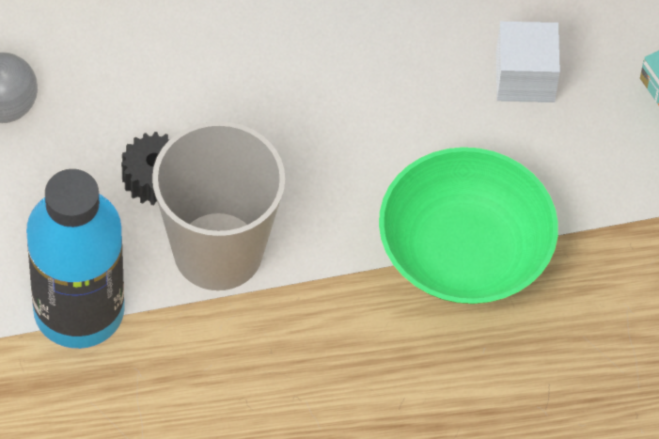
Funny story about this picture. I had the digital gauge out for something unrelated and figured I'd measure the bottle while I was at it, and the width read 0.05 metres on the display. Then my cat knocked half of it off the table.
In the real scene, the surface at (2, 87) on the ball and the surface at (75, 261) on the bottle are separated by 0.16 metres, point to point.
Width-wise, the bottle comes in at 0.05 metres.
